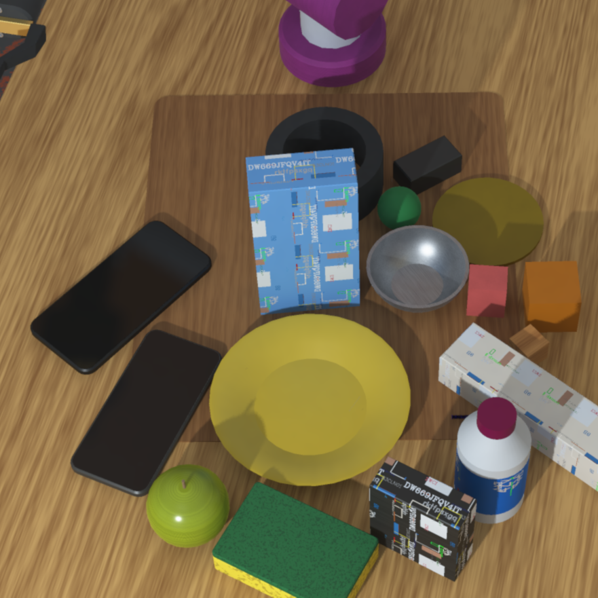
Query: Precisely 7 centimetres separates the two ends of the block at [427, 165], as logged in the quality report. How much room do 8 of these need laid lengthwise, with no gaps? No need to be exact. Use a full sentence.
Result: That comes to 56 centimetres.
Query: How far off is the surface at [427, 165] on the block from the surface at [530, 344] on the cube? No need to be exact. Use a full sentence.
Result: Taking depth into account, the surface at [530, 344] on the cube and the surface at [427, 165] on the block are 23 centimetres apart.
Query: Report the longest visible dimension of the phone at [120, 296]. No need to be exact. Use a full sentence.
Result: Along its longest axis, the phone at [120, 296] measures 18 centimetres.
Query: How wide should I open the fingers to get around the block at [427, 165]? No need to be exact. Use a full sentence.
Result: The block at [427, 165] measures 4 centimetres across.
